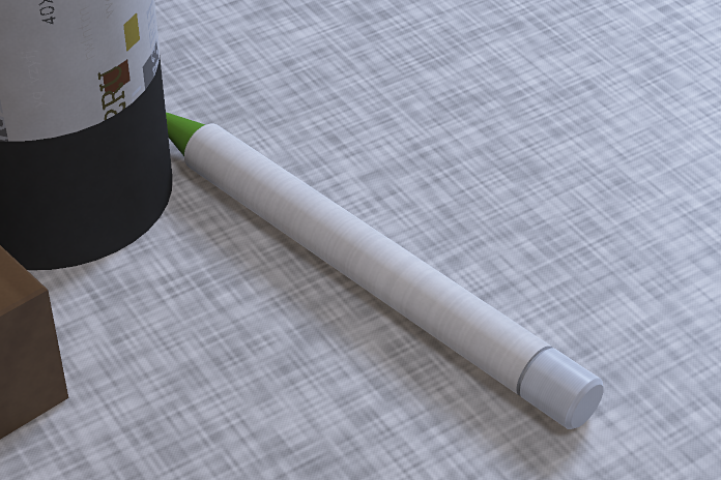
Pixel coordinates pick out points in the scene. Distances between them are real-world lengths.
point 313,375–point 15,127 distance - 0.085 m.
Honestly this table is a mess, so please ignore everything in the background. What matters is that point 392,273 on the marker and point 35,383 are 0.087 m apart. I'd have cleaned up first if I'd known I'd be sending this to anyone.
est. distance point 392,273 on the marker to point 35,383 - 0.087 m.
